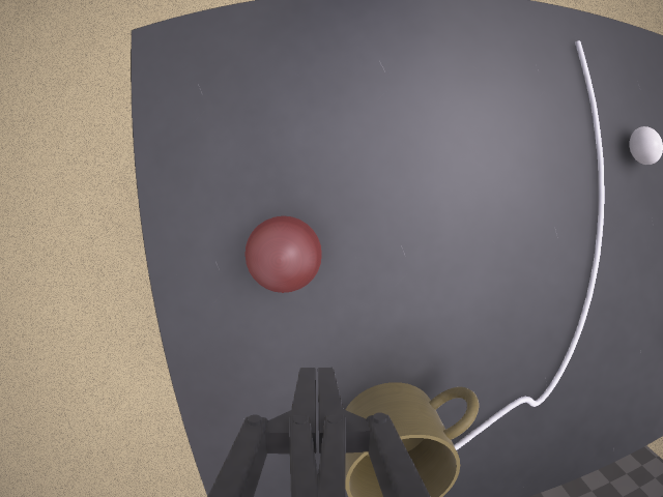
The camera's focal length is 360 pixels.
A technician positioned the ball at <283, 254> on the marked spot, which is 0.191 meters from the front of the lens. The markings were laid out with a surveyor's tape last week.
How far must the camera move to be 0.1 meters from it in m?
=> 0.091 meters
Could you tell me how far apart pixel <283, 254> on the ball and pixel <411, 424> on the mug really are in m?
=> 0.127 meters
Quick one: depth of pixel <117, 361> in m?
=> 0.925 meters
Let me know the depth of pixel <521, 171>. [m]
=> 0.233 meters
